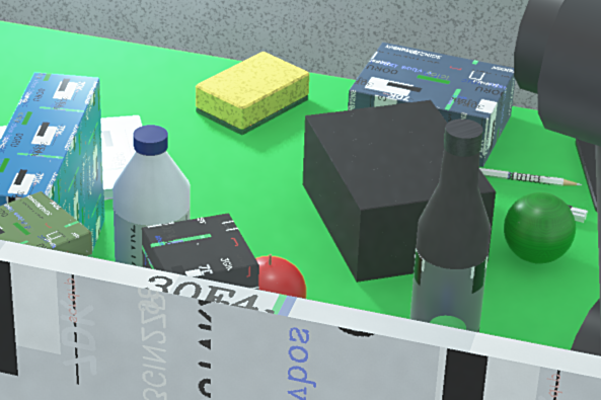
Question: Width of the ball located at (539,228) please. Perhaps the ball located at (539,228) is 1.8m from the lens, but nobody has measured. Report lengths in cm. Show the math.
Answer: Depth ≈ 165.0 cm
Edges: (504, 227), (575, 227)
Size in the image = 575 - 504 = 71 px
Focal length ≈ 1790 px
Actual size = depth * size in the image / focal length = 165.0 * 71 / 1790 = 6.5 cm
